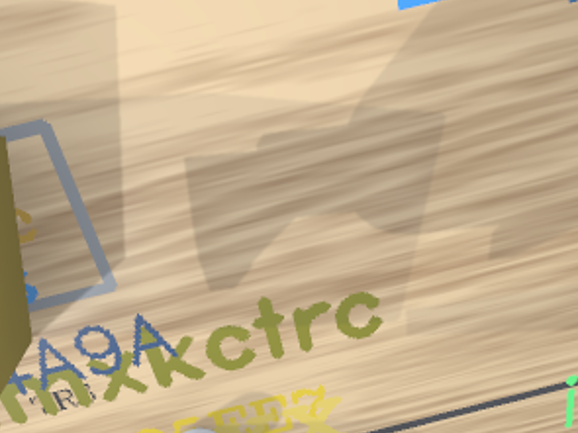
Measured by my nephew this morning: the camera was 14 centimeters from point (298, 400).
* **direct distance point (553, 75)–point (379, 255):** 6 centimeters.
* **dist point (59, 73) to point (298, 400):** 10 centimeters.
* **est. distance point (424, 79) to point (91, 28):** 7 centimeters.
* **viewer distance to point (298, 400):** 14 centimeters.
